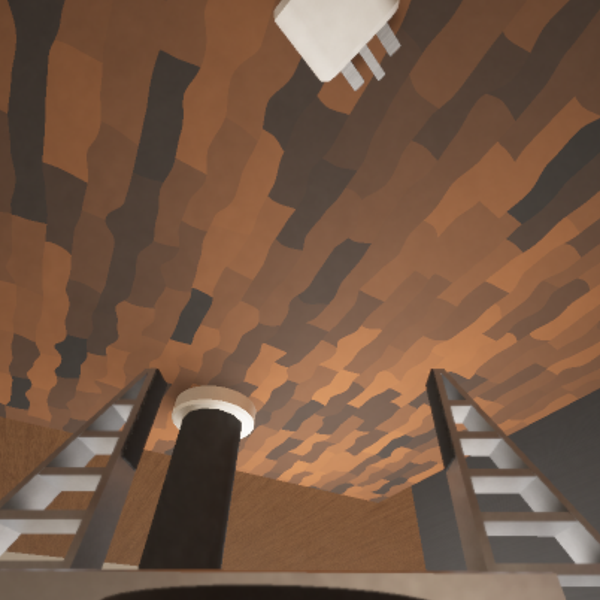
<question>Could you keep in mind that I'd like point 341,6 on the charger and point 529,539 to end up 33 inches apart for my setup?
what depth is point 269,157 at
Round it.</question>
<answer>9 inches</answer>
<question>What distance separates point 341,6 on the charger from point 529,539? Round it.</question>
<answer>24 inches</answer>
